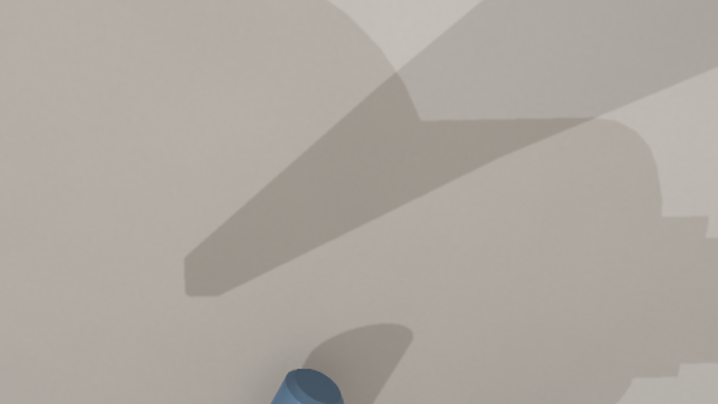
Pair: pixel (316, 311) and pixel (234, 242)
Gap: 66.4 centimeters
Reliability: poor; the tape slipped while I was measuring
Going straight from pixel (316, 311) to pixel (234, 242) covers 1.5 centimeters.
